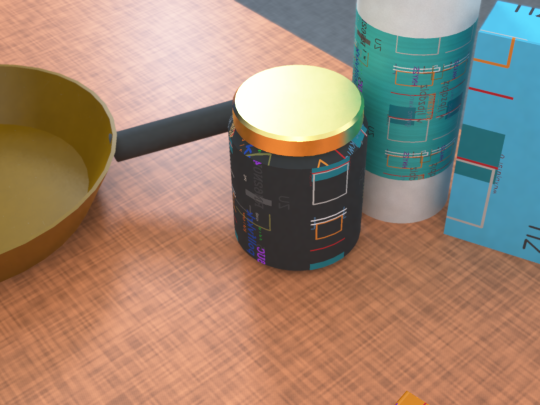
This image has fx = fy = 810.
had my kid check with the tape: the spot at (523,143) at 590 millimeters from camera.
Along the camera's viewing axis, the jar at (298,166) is 573 millimeters out.
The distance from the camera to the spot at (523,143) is 590 millimeters.
